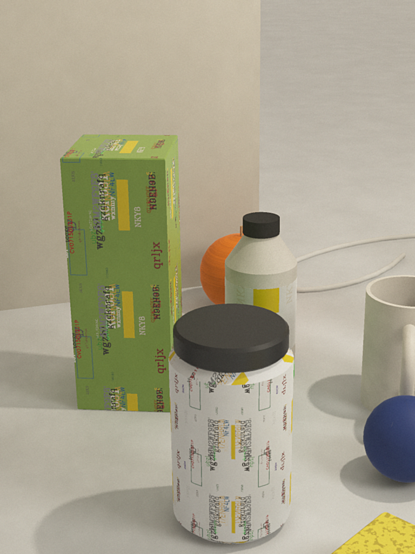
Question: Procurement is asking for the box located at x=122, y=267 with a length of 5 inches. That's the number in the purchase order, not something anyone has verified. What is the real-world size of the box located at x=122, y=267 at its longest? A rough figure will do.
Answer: 8 inches

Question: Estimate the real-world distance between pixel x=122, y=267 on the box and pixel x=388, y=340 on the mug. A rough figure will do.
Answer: 8 inches

